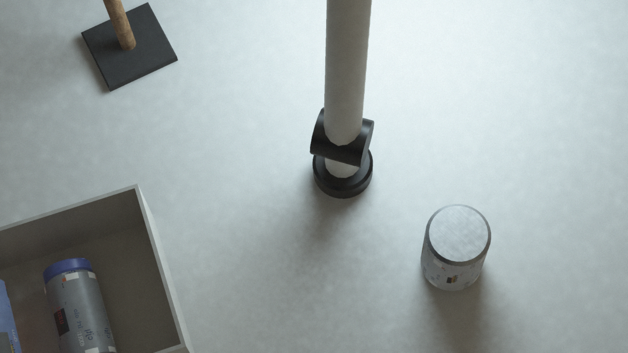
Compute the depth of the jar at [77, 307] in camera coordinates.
About 134 cm
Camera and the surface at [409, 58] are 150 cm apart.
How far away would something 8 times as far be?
1200 cm
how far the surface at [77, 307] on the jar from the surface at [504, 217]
About 52 cm
